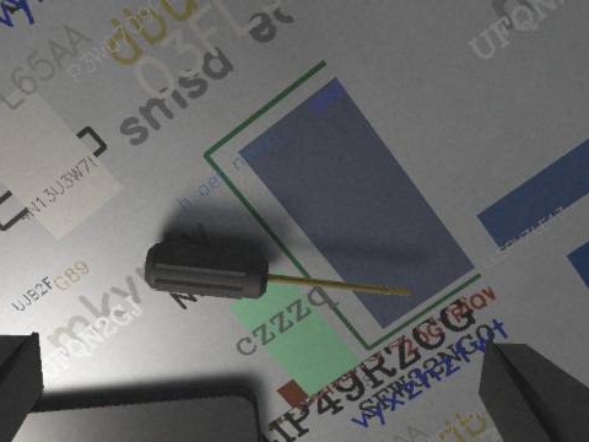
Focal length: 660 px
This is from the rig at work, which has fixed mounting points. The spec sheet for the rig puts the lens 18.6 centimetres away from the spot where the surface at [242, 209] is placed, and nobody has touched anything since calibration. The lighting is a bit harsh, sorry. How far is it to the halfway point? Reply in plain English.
That would be 9.3 centimetres.
